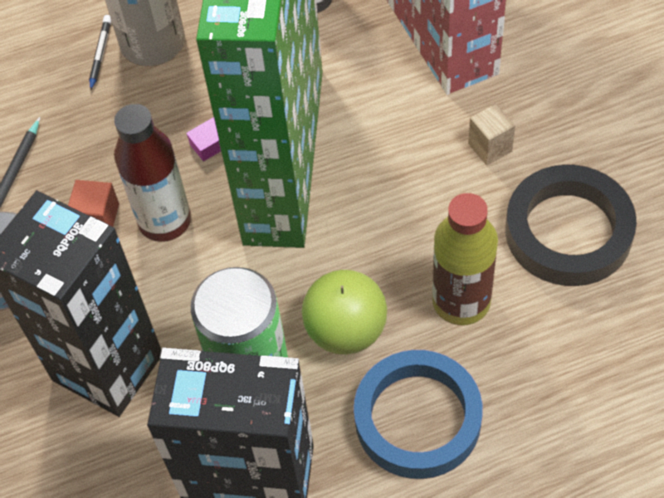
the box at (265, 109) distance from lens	935 mm
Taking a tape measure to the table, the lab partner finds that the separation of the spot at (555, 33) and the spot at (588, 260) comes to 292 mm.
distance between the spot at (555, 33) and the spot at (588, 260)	292 mm
